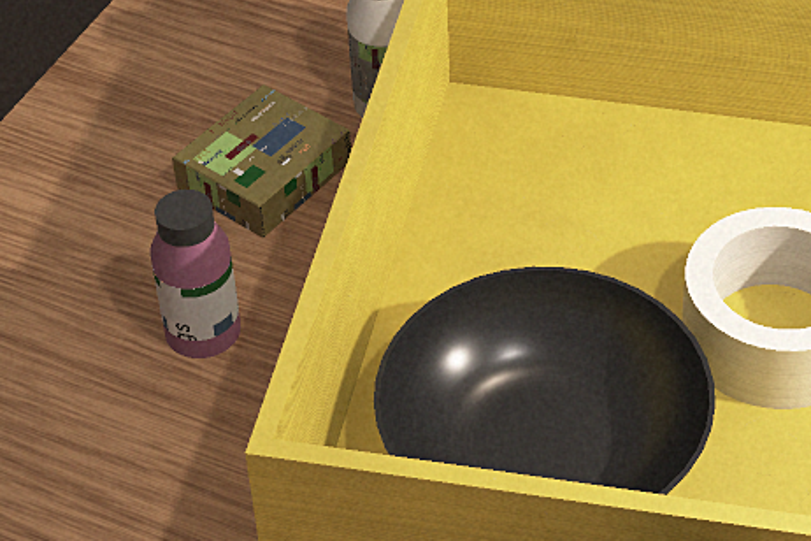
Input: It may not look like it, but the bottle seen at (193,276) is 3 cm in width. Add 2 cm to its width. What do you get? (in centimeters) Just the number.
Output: 5
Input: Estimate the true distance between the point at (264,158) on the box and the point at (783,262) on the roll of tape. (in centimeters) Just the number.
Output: 22
